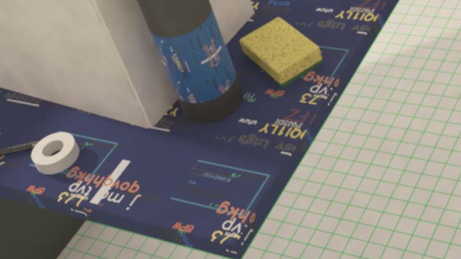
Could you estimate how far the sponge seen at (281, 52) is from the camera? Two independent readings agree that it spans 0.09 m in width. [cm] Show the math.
Physical size = 9.0 cm (as stated)
Opposite edges: (264, 71), (298, 31)
Apparent size = √((298 − 264)² + (71 − 31)²) = 52 px
Focal length ≈ 950 px
Distance = focal length × physical size / apparent size = 950 × 9.0 / 52 = 164.4 cm
